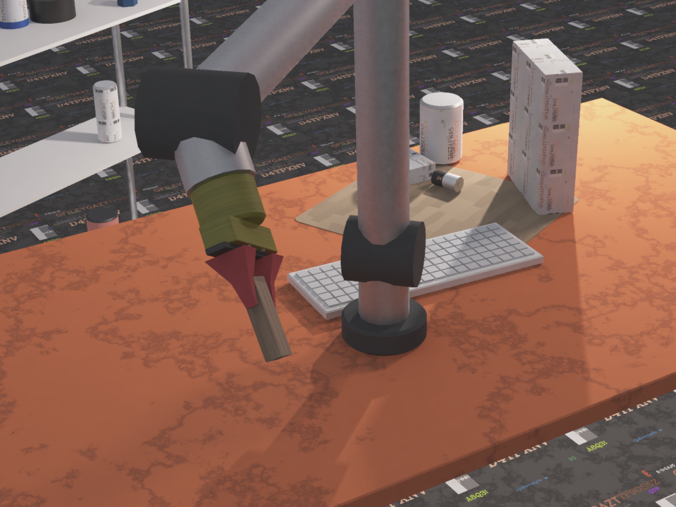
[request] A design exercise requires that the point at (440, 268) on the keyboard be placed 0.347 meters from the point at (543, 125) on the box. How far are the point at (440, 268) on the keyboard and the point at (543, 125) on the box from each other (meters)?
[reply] ~0.301 meters.
